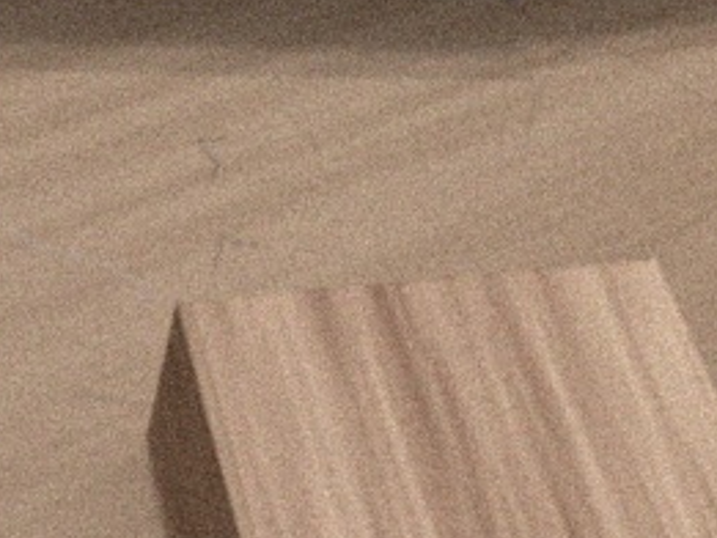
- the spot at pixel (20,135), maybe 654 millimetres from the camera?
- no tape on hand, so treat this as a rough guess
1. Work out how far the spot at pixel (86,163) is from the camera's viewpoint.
165 millimetres.
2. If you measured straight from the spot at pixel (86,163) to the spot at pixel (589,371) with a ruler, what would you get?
57 millimetres.
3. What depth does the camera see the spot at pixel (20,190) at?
161 millimetres.
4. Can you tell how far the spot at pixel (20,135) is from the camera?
165 millimetres.
